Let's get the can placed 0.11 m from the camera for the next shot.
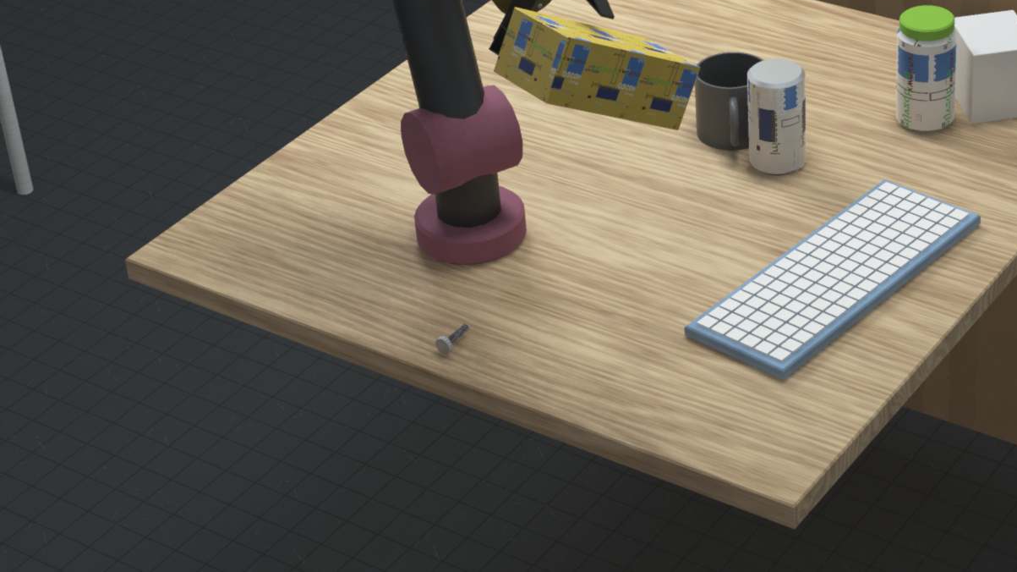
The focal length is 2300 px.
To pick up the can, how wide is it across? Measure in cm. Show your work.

Distance from the camera ≈ 263.1 cm
Edges: (748, 117), (805, 116)
Apparent size = √((805 - 748)² + (117 - 116)²) = 57 px
Real size = distance from the camera · apparent size / focal length = 263.1 · 57 / 2300 = 6.5 cm
